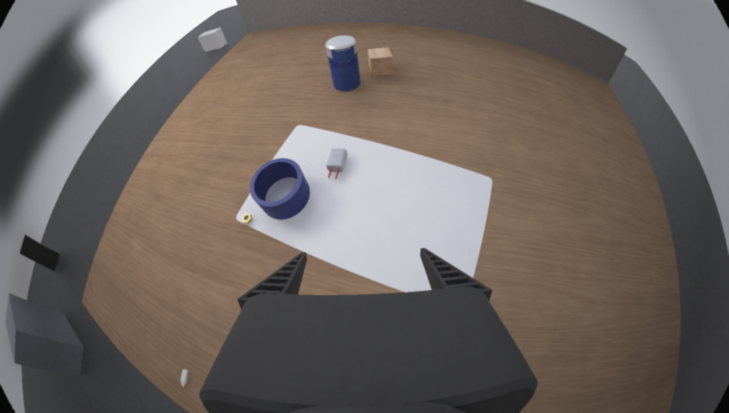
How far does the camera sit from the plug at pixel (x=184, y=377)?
~10.8in
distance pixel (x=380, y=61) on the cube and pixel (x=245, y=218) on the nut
~18in
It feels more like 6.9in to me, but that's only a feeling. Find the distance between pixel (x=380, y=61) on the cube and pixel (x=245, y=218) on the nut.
~18in
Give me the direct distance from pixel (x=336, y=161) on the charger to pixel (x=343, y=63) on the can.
~9in
